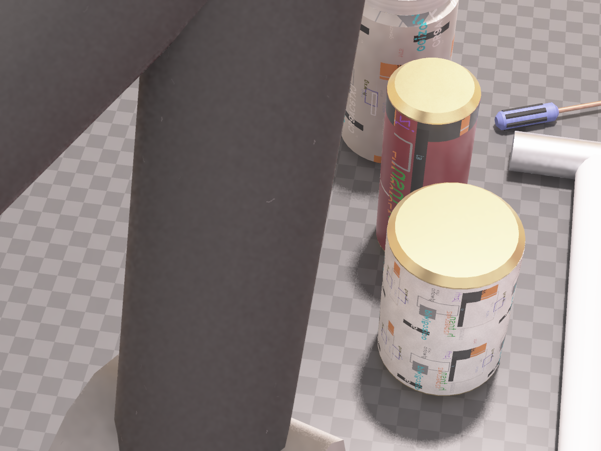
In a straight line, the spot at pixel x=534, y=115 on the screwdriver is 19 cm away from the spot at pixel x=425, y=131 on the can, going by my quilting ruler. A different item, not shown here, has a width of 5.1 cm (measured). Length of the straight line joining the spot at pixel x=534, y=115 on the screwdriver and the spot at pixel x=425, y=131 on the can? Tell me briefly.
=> 19 cm, going by the figure you gave.
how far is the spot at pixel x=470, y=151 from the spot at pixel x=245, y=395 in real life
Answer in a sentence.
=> I get 31.2 cm.
